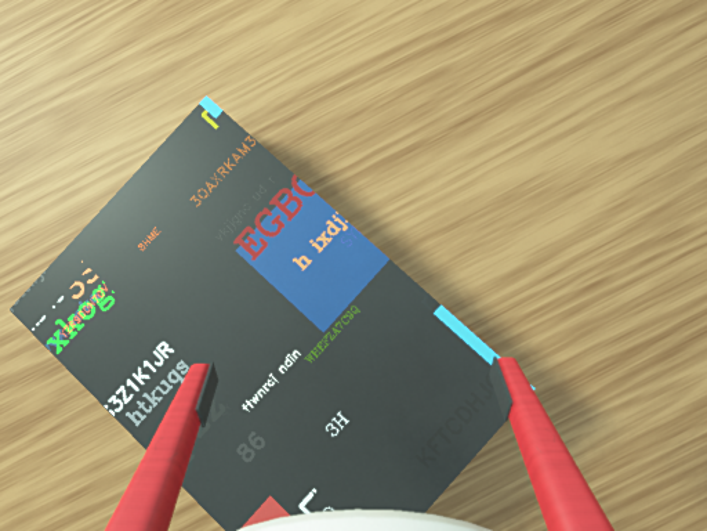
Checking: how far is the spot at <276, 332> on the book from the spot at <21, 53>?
Around 21 centimetres, point to point.

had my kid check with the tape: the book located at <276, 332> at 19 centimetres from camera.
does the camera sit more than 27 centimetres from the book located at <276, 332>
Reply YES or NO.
NO.

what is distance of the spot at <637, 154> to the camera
The depth is 22 centimetres.

